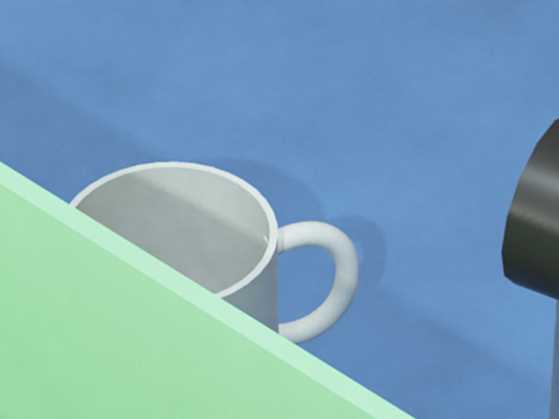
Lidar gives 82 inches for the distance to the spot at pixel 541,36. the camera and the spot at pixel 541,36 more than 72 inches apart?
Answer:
Yes.
